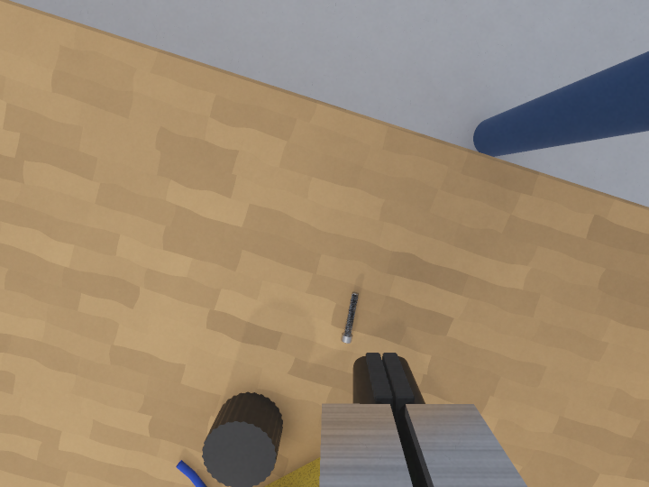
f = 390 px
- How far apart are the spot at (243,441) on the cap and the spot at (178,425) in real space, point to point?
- around 5.3 cm
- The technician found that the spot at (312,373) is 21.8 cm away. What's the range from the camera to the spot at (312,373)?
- 21.8 cm
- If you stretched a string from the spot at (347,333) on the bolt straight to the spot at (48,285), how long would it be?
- around 16.7 cm
